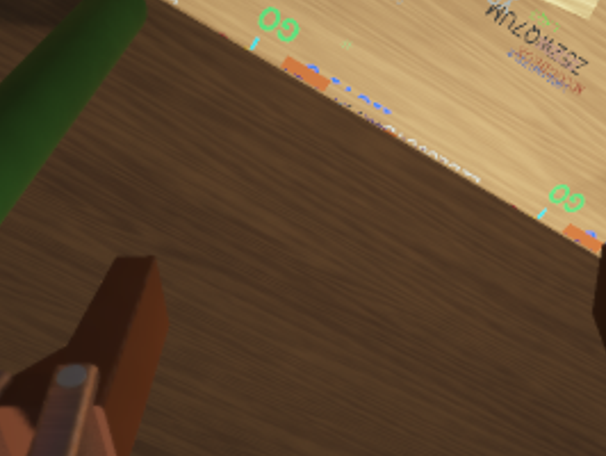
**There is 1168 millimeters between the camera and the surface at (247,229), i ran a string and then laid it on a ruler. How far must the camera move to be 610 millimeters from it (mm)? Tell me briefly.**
That comes to 558 millimeters.

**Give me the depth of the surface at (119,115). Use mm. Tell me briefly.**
The depth of the surface at (119,115) is 1084 millimeters.

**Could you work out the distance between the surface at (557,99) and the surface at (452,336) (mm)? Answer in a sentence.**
In the real scene, the surface at (557,99) and the surface at (452,336) are separated by 986 millimeters, point to point.

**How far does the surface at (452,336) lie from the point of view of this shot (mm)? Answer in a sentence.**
The camera is separated from the surface at (452,336) by 1251 millimeters.

